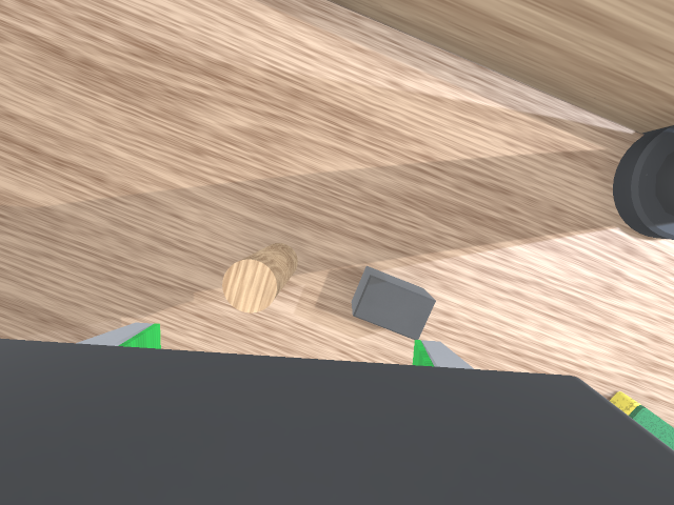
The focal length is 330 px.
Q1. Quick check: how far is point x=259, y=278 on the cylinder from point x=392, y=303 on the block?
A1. 102 mm.

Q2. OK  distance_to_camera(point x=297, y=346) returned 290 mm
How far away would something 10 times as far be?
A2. 2900 mm.

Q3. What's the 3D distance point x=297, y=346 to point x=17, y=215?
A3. 263 mm.

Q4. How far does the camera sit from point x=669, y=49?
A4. 184 mm.

